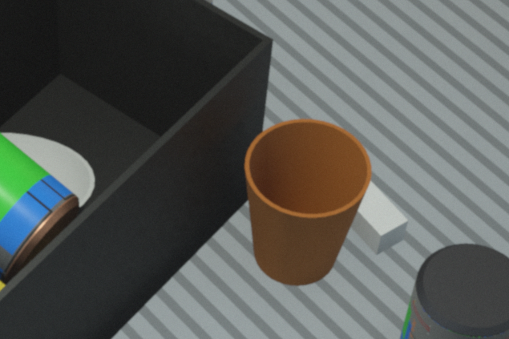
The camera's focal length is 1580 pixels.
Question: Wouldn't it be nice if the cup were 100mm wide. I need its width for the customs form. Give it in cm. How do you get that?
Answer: Distance from the camera ≈ 111.3 cm
Endpoints: (246, 177), (351, 223)
Size in pixels = √((351 - 246)² + (223 - 177)²) = 115 px
True size = distance from the camera × size in pixels / focal length = 111.3 × 115 / 1580 = 8.1 cm
